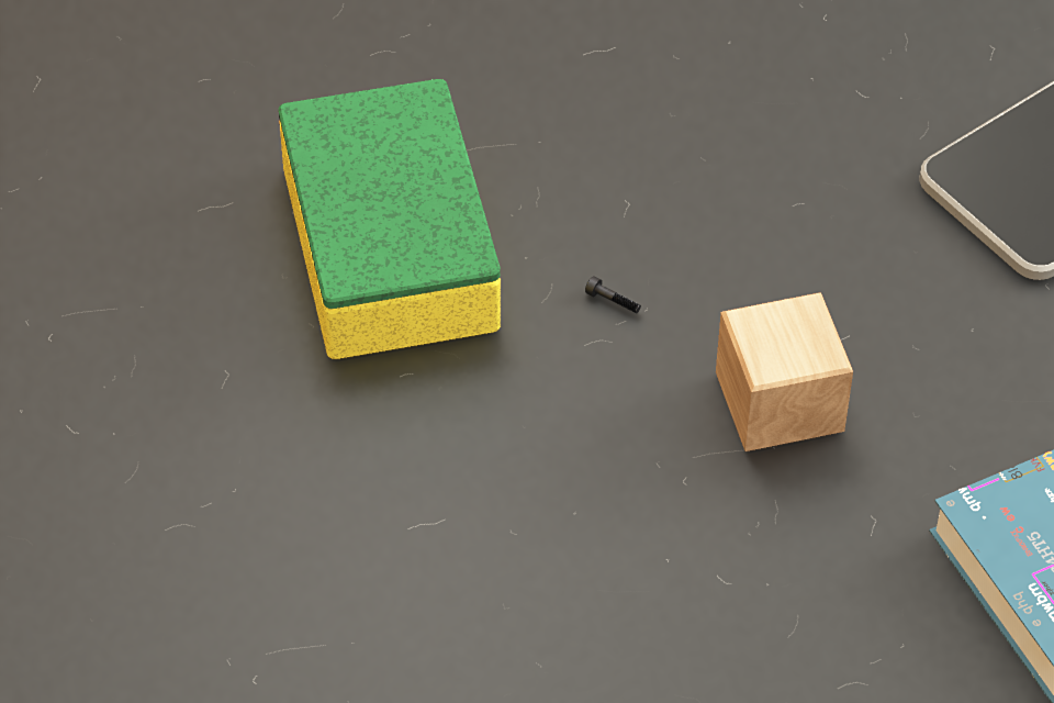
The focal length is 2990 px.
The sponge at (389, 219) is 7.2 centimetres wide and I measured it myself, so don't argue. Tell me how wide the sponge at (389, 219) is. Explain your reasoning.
True size ≈ 7.2 cm (from the question)
There's nothing to calculate: the width is 7.2 cm.
